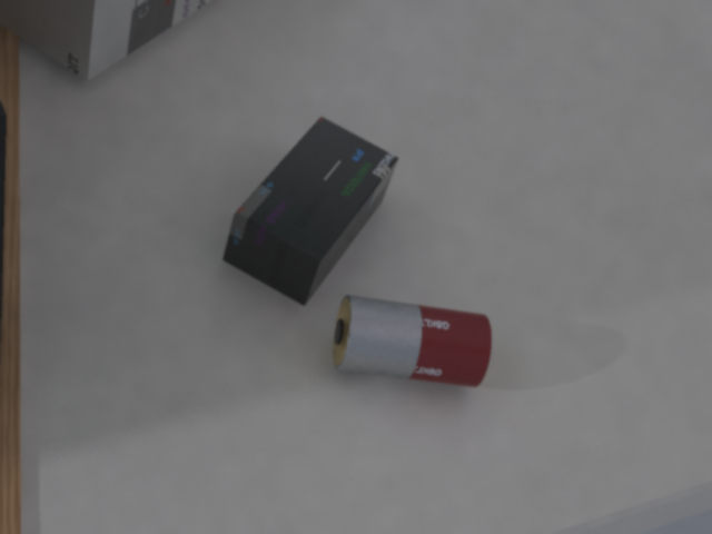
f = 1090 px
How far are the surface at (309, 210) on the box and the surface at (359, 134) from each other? Roughly 8.5 cm.
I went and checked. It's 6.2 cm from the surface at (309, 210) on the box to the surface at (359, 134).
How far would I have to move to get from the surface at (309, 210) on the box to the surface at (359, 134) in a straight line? 6.2 cm.
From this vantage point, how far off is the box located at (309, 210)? Roughly 28.2 cm.
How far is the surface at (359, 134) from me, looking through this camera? Roughly 33.7 cm.
